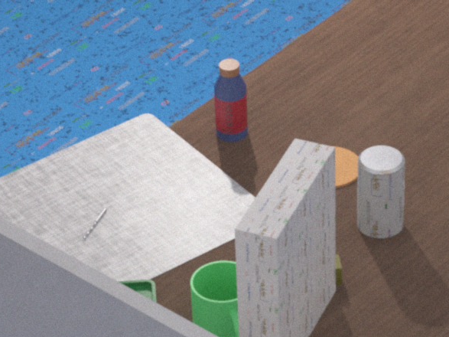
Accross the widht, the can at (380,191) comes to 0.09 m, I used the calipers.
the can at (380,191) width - 0.09 m.
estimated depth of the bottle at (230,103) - 4.42 m.
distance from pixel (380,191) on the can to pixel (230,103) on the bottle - 0.45 m.
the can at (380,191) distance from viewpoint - 4.14 m.
